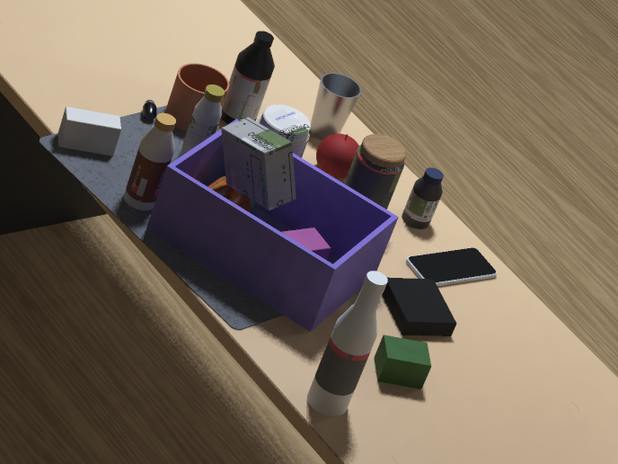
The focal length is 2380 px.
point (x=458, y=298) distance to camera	369 cm
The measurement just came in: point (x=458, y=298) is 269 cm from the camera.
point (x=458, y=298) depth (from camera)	269 cm
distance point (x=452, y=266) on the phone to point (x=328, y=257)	15 cm
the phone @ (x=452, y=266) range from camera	272 cm
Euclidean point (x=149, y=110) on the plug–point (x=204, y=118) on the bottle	10 cm
